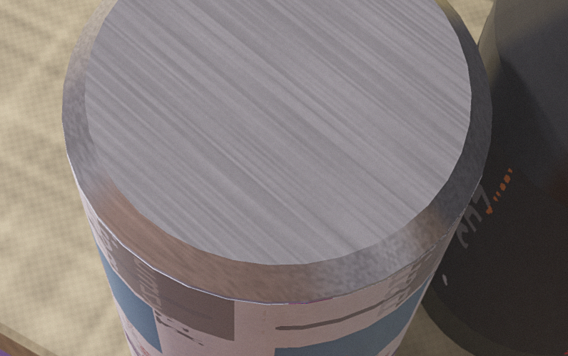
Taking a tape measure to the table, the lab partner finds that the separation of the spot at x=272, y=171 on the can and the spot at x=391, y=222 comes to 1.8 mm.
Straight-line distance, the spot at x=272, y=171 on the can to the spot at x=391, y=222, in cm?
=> Roughly 1.8 centimeters. The 1.8 mm figure must have the wrong number or unit.
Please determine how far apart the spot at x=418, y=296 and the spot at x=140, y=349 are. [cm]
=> Looks like 6 centimeters.
